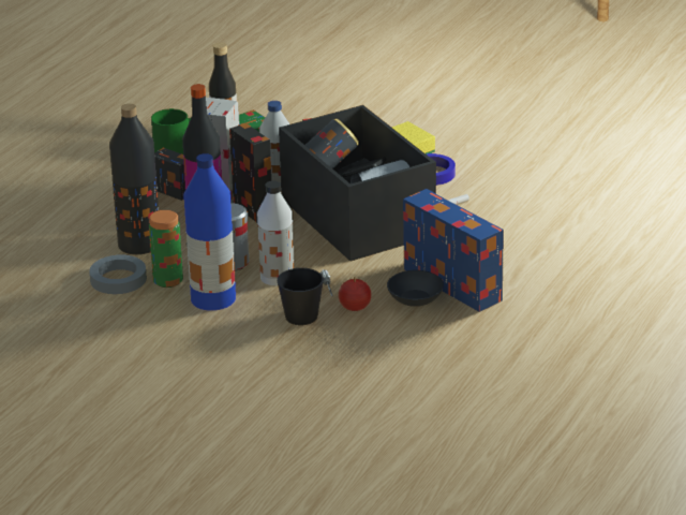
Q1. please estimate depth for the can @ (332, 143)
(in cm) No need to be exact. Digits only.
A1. 451

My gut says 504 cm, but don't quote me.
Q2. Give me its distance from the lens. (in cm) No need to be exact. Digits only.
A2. 451

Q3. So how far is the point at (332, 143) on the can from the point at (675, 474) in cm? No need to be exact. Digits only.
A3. 113

